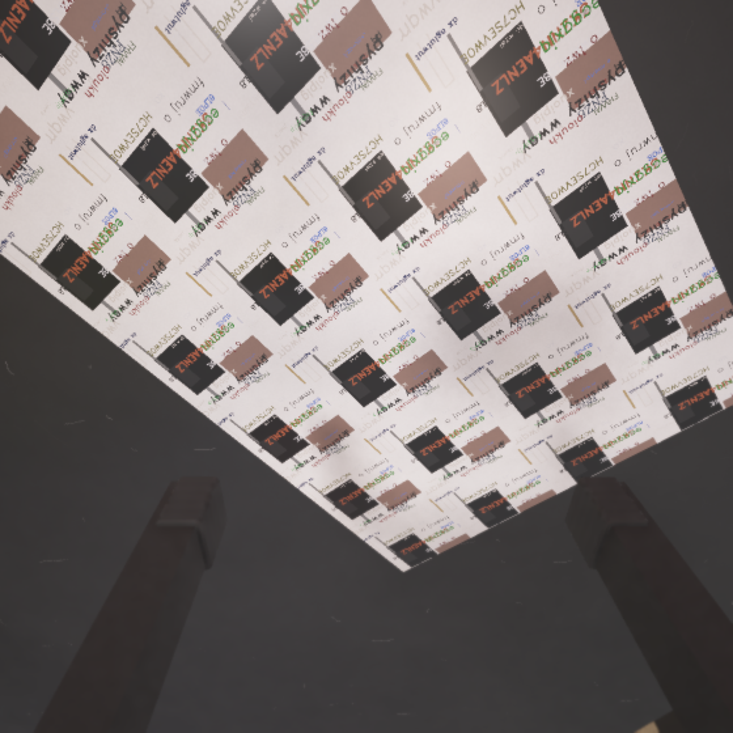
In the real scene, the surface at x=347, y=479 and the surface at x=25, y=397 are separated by 15.8 cm, point to point.
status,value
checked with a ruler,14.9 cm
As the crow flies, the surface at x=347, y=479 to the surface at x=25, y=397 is 14.9 cm.
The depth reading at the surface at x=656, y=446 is 20.3 cm.
